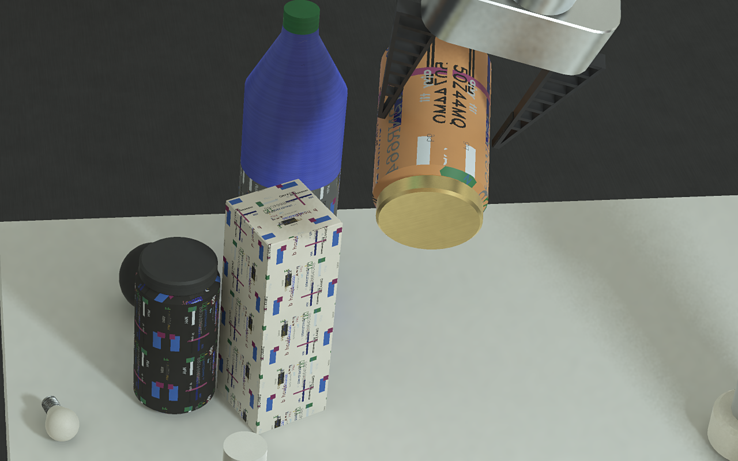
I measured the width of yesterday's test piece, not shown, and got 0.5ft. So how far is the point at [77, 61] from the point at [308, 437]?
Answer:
About 6.3ft.
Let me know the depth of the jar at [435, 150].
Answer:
About 4.8ft.
